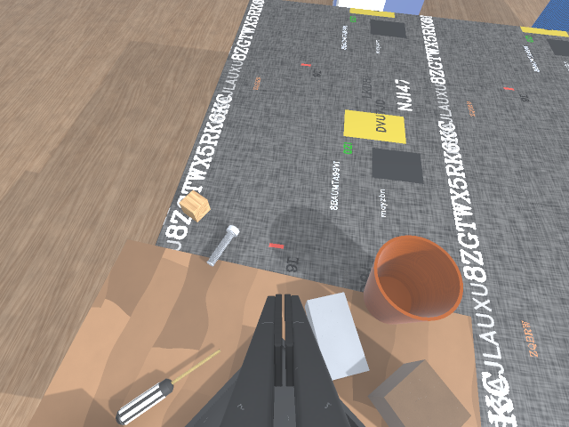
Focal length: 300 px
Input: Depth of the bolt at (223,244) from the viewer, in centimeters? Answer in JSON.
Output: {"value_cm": 37.5}
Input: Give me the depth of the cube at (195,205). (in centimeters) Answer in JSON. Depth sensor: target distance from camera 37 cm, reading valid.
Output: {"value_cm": 37}
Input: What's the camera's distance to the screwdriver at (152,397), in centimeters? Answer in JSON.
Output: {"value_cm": 27.6}
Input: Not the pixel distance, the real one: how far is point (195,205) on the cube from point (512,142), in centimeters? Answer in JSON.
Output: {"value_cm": 49.1}
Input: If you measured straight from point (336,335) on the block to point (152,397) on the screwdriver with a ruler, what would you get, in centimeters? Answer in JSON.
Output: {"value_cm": 17.9}
